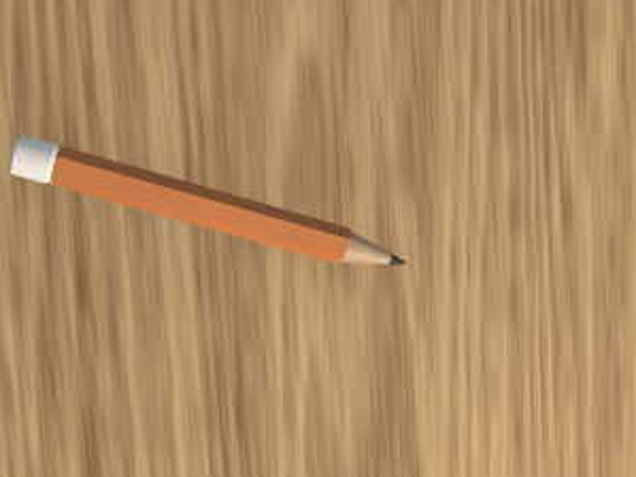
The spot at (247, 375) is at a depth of 31.5 cm.
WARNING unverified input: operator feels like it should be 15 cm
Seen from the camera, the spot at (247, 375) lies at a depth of 31.5 cm.
